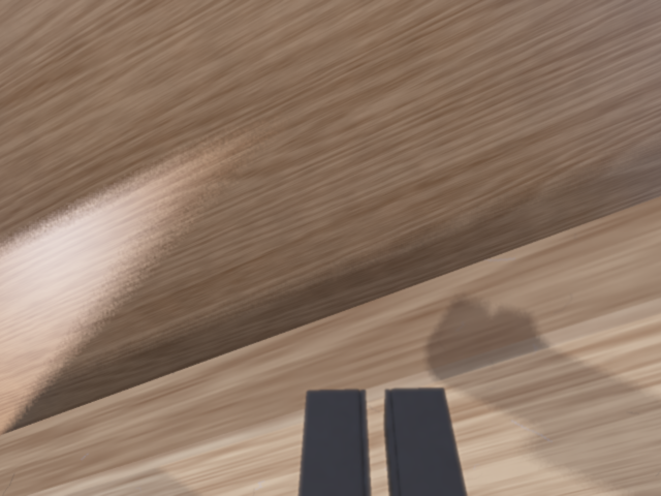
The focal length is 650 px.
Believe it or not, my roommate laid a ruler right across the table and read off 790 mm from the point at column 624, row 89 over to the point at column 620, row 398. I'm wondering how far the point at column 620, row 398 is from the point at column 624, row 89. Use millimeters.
790 mm
